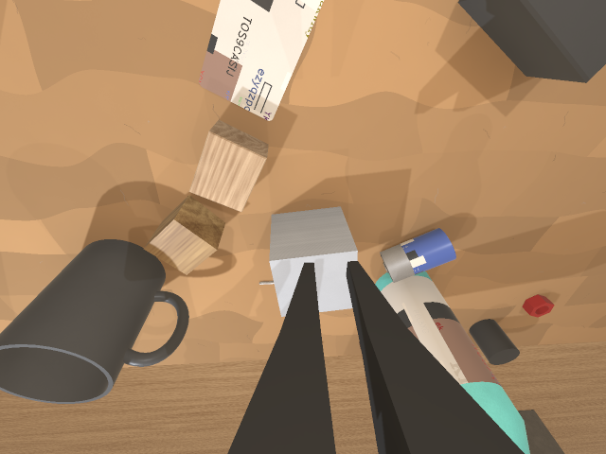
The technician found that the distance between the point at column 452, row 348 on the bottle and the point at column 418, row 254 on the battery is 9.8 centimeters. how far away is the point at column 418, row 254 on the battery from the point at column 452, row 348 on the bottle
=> 9.8 centimeters
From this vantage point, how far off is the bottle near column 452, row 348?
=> ~25.8 centimeters
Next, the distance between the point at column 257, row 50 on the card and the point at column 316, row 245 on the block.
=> ~16.7 centimeters
